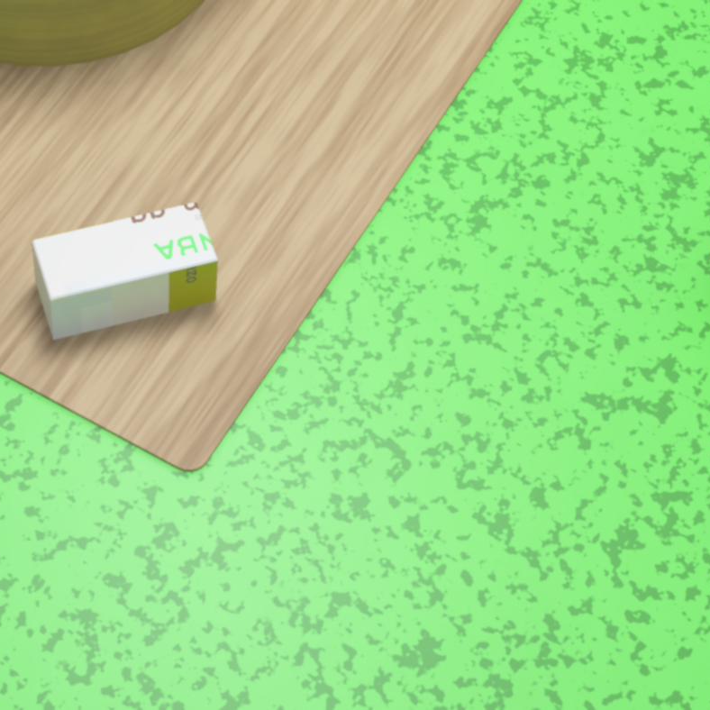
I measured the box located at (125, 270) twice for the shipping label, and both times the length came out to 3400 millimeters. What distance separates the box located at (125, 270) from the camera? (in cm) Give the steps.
3400 millimeters can't be right, so I'll go by the picture.
Real size ≈ 7.8 cm
Endpoints: (38, 290), (213, 249)
Size in the image = √((213 - 38)² + (290 - 249)²) = 180 px
Focal length ≈ 2010 px
Distance from the camera = focal length · real size / size in the image = 2010 · 7.8 / 180 = 87.1 cm
